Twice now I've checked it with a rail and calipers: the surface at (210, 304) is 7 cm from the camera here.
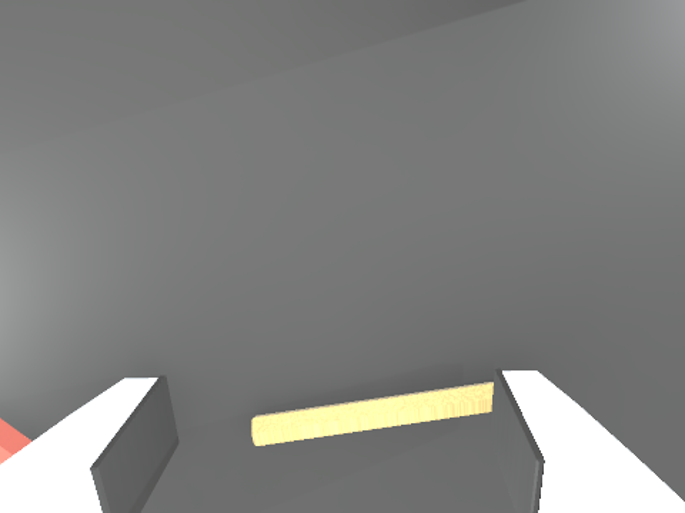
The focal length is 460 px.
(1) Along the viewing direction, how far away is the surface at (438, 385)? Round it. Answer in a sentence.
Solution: The depth is 8 cm.
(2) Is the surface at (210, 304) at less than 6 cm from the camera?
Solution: no
